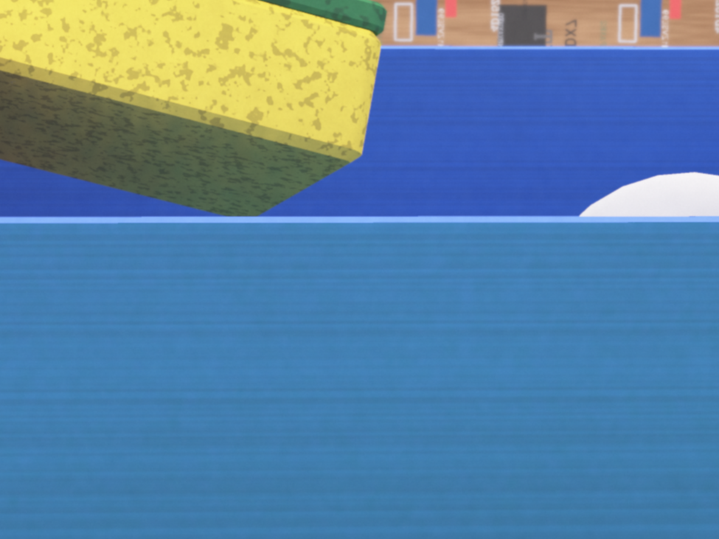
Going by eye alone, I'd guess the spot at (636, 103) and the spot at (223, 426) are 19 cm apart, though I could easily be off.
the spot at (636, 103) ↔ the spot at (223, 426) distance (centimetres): 32
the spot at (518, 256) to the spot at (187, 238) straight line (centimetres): 6
